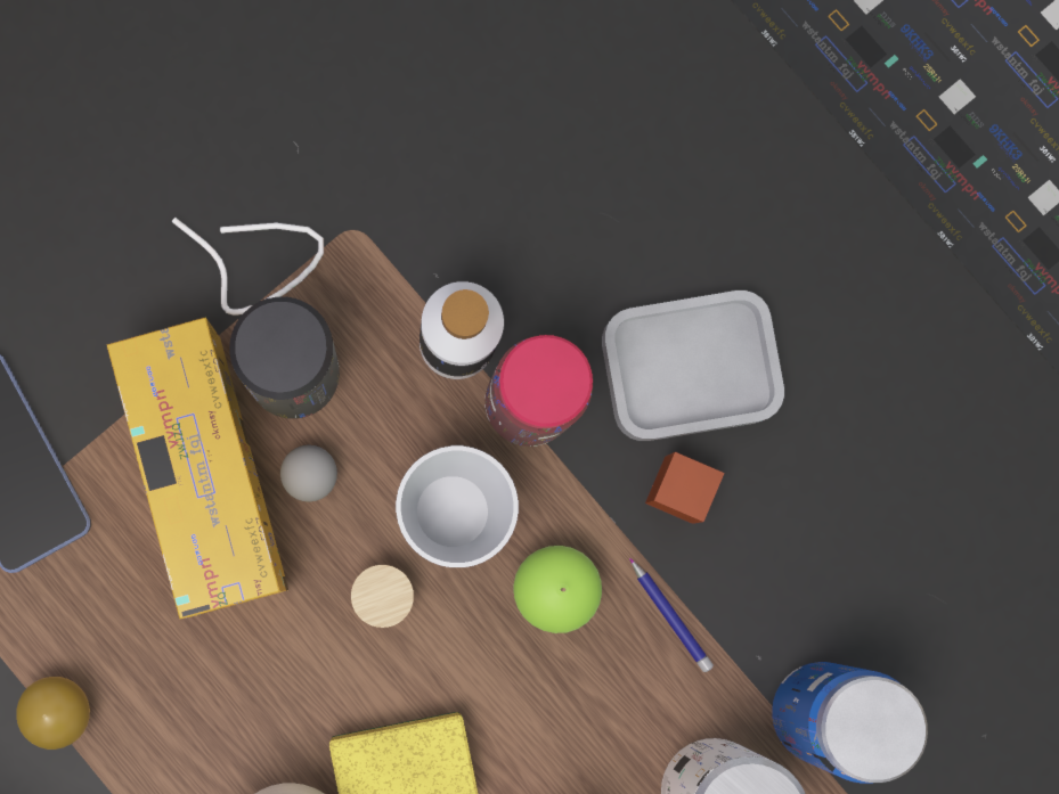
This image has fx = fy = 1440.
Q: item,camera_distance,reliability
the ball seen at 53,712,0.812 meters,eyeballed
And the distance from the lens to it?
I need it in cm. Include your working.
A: Real size ≈ 4.9 cm
Opposite edges: (16, 713), (89, 713)
Apparent size = 89 − 16 = 73 px
Depth = focal length × real size / apparent size = 1440 × 4.9 / 73 = 96.7 cm
